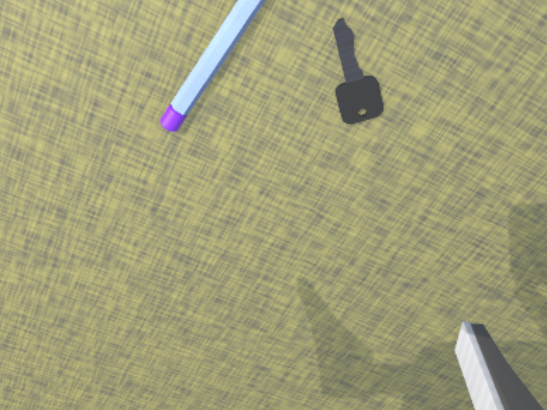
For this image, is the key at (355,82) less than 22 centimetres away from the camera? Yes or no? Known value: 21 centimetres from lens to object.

Yes

